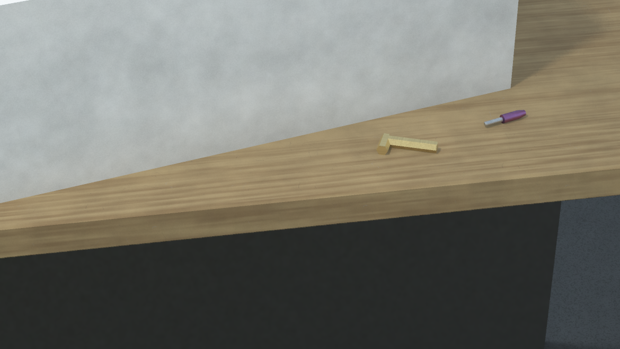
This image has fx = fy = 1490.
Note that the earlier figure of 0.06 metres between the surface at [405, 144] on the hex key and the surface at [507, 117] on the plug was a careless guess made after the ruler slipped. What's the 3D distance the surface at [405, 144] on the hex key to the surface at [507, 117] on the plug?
0.1 metres

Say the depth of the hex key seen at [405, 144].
1.24 metres

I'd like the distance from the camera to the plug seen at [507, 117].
1.28 metres

